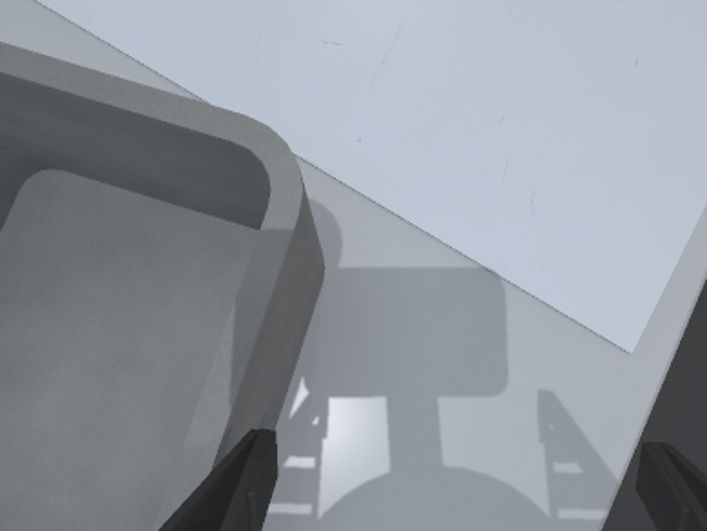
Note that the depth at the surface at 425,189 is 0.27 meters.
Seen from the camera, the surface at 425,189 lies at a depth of 0.27 meters.
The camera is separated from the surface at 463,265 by 0.266 meters.
